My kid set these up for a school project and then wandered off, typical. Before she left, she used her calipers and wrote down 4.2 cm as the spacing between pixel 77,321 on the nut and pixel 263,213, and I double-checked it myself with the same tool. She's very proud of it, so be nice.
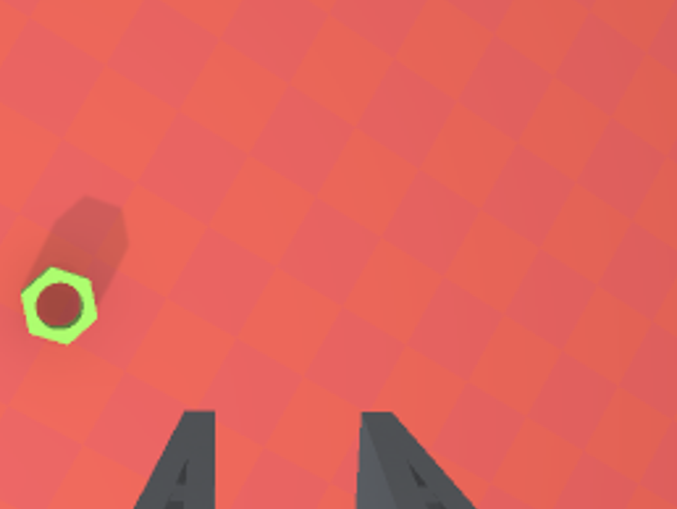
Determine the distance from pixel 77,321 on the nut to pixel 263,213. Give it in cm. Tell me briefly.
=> 4.2 cm, going by the figure you gave.
